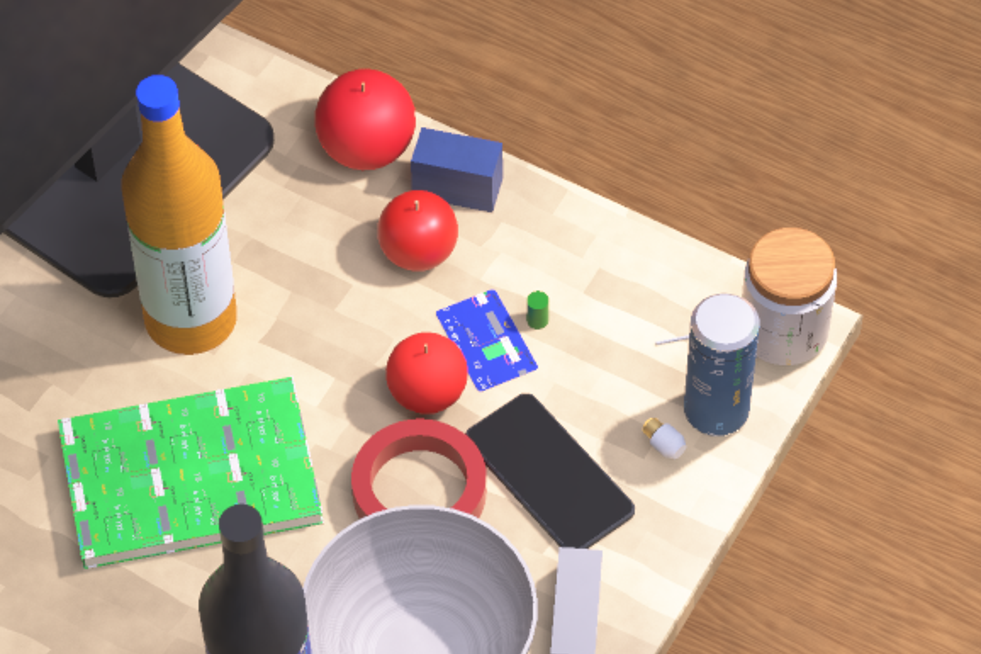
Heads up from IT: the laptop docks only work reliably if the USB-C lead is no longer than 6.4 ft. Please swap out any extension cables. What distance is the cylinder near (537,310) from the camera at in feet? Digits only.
8.9

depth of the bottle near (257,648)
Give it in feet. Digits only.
7.7

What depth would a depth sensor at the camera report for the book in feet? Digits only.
8.6

